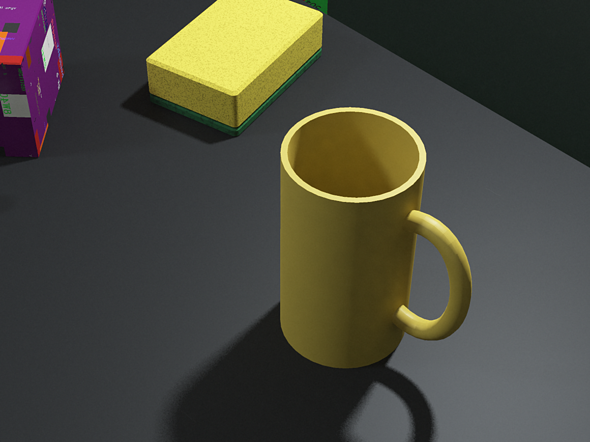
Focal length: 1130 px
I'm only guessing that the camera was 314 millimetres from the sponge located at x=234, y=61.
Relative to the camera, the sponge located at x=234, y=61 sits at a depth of 695 millimetres.
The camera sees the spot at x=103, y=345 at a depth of 577 millimetres.
